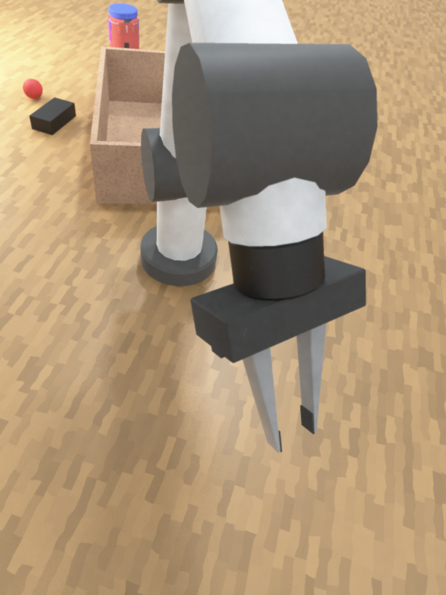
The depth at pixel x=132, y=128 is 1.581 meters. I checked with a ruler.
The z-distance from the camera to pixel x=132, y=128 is 1.581 meters.
